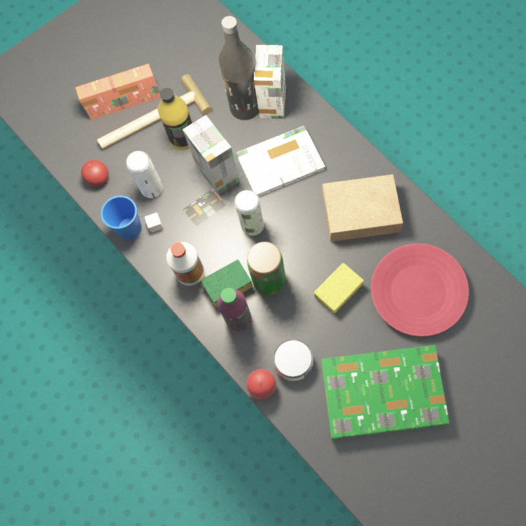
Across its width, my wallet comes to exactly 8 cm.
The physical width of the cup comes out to 10 cm.
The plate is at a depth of 151 cm.
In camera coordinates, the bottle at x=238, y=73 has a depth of 148 cm.
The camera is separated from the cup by 156 cm.
